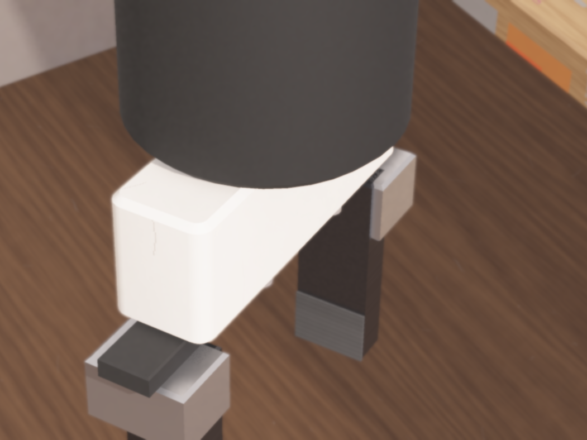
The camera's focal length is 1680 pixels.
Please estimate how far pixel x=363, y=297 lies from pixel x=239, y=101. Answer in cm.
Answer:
About 12.4 cm.
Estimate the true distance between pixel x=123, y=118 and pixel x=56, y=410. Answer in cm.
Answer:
About 140 cm.
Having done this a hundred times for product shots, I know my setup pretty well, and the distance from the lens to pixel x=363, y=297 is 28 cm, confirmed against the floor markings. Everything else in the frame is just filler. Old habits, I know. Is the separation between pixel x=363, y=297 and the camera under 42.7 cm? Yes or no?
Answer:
Yes.
